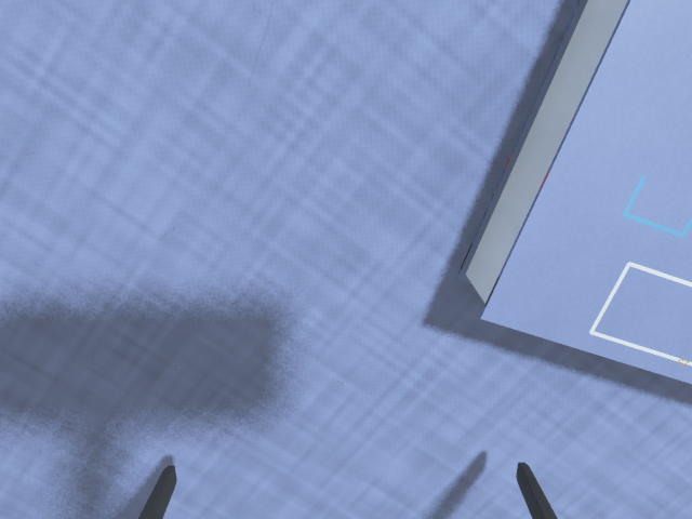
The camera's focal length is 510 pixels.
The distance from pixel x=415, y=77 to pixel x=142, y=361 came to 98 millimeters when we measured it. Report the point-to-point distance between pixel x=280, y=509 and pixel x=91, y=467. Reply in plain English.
As the crow flies, pixel x=280, y=509 to pixel x=91, y=467 is 55 millimeters.
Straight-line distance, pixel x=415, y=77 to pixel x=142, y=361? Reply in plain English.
Pixel x=415, y=77 and pixel x=142, y=361 are 98 millimeters apart.
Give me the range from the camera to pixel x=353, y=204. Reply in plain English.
The range from the camera to pixel x=353, y=204 is 122 millimeters.
